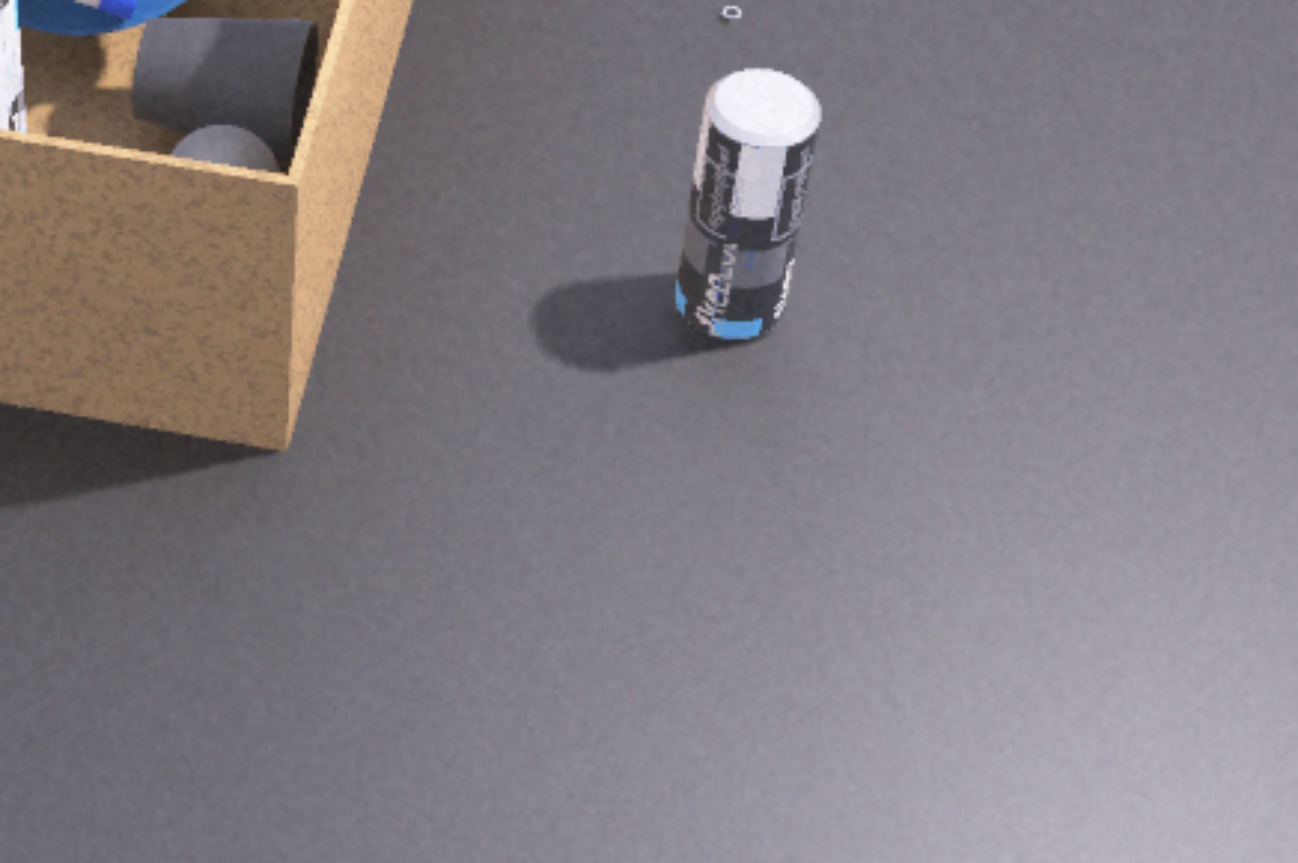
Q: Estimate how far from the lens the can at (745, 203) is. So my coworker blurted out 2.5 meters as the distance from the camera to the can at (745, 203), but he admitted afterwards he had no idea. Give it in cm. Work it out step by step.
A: Real size ≈ 5.1 cm
Edge pixels: (693, 195), (801, 213)
Apparent size = √((801 − 693)² + (213 − 195)²) = 109 px
Focal length ≈ 3390 px
Distance = focal length × real size ÷ apparent size = 3390 × 5.1 ÷ 109 = 158.6 cm
